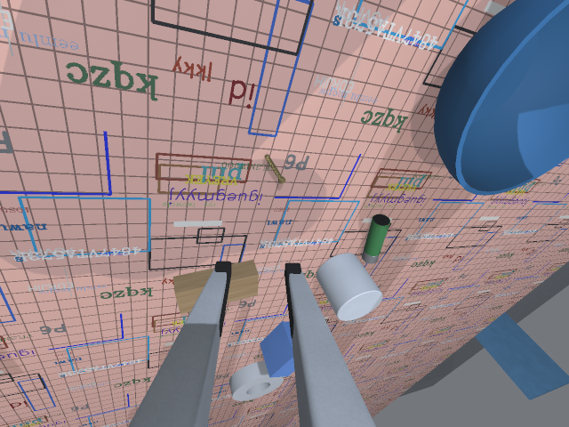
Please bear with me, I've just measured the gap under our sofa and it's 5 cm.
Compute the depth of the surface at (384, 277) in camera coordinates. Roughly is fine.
33 cm

